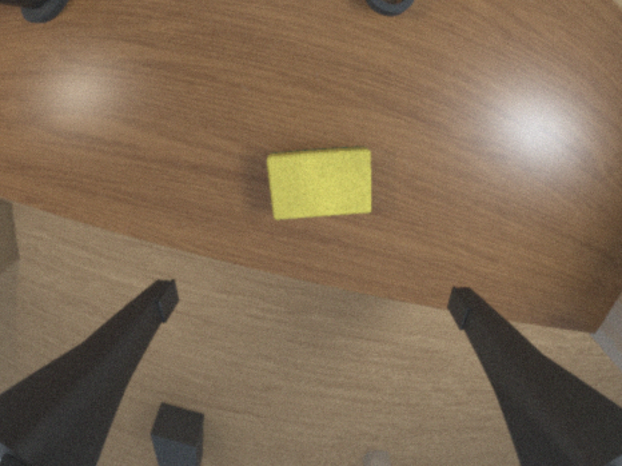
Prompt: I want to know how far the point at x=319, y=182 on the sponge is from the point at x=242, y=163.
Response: roughly 3.5 inches

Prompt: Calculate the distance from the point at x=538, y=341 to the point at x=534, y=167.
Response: roughly 59.5 inches

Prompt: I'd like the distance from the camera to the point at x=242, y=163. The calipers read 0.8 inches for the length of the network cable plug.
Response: roughly 13.3 inches

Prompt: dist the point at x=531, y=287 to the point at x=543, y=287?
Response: roughly 1.1 inches

